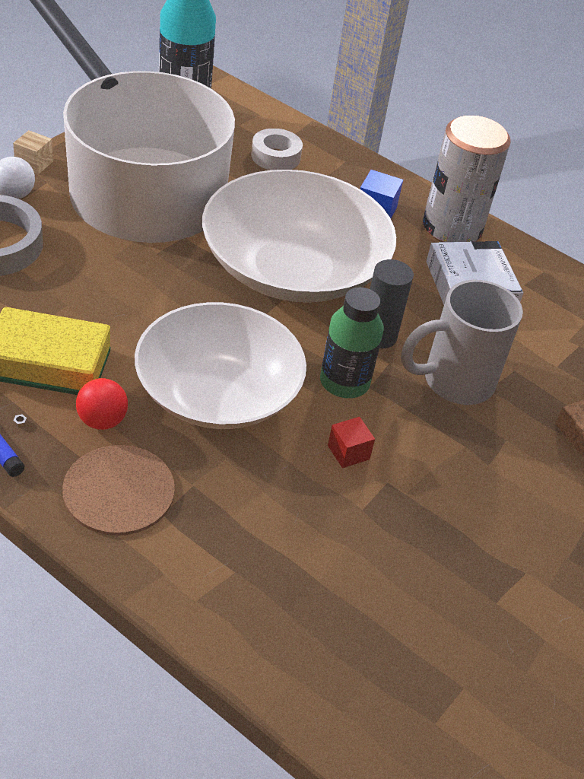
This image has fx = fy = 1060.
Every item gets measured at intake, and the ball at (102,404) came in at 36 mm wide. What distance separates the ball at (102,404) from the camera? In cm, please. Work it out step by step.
Real size ≈ 3.6 cm (given)
Edge pixels: (76, 403), (127, 403)
Apparent size = 127 - 76 = 51 px
Depth = focal length · real size / apparent size = 1060 · 3.6 / 51 = 74.8 cm
